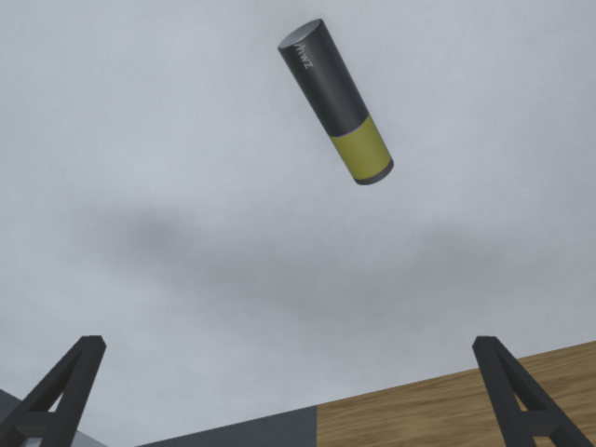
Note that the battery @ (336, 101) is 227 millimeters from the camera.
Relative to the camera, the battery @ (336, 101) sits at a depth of 227 millimeters.
